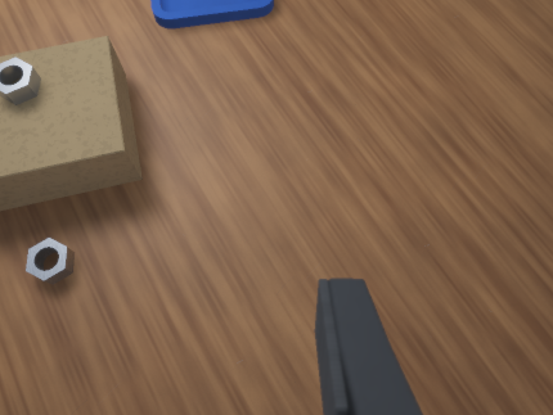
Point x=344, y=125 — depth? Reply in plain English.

I'd say 14.2 inches.

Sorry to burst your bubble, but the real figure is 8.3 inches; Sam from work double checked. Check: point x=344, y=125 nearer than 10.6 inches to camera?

yep

